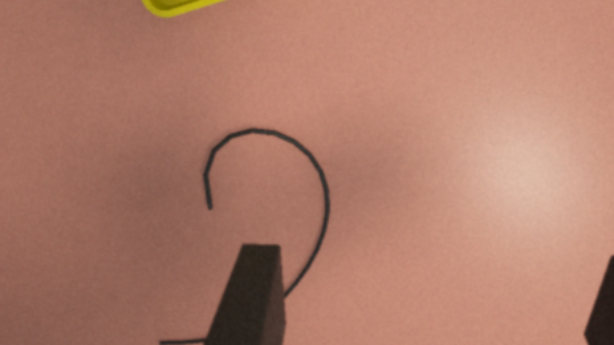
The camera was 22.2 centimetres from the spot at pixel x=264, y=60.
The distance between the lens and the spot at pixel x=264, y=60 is 22.2 centimetres.
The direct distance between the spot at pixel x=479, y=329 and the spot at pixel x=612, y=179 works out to 10.9 centimetres.
